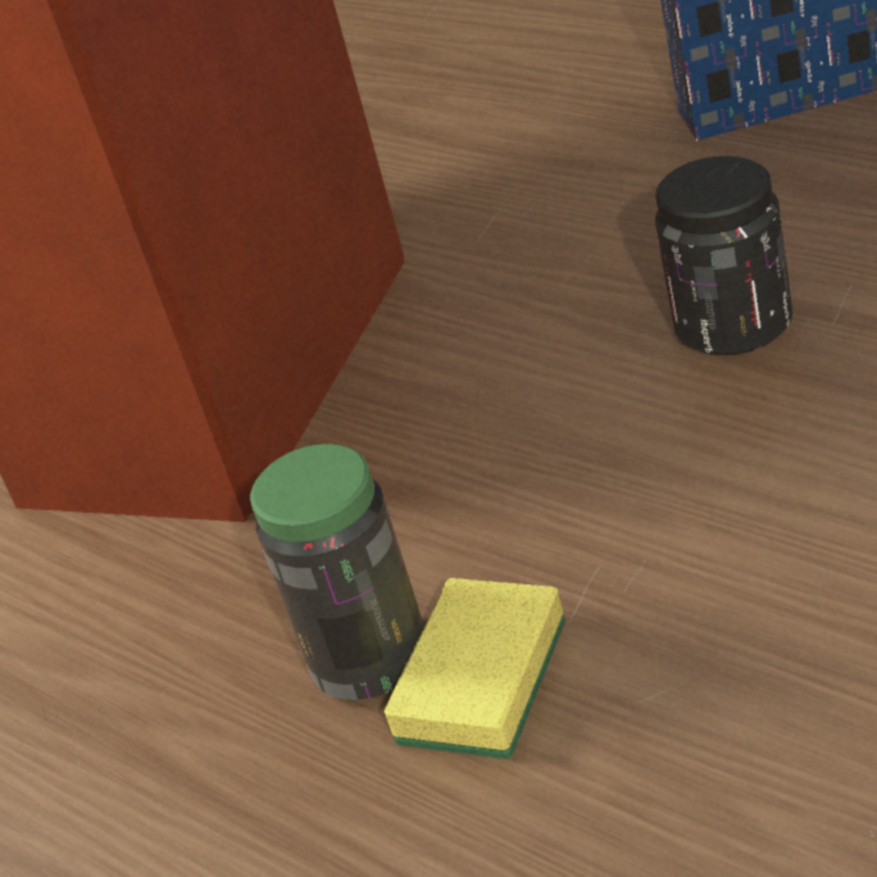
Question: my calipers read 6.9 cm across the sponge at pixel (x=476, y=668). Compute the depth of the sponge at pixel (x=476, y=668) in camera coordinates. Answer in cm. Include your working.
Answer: Physical size ≈ 6.9 cm (given)
Edges: (417, 642), (537, 690)
Size in the image = √((537 - 417)² + (690 - 642)²) = 129 px
Focal length ≈ 1730 px
Distance from the camera = focal length · physical size / size in the image = 1730 · 6.9 / 129 = 92.5 cm
